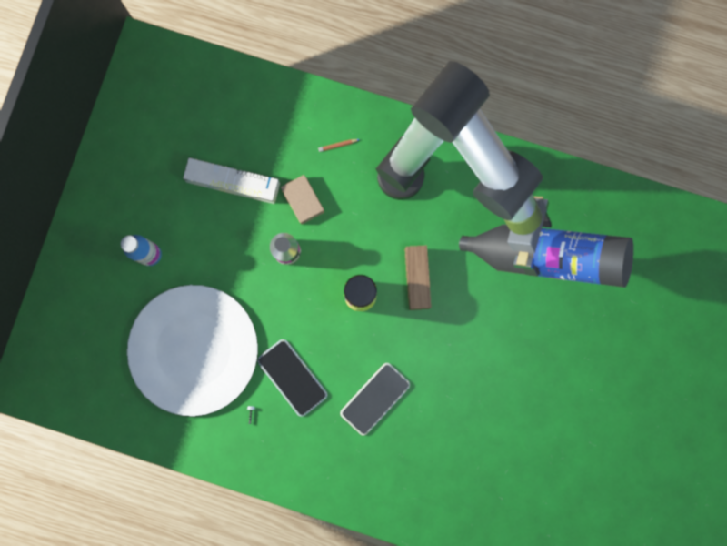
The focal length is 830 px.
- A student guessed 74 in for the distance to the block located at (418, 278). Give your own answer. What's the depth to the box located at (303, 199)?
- Approximately 68.9 in.
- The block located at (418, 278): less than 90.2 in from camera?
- Yes.
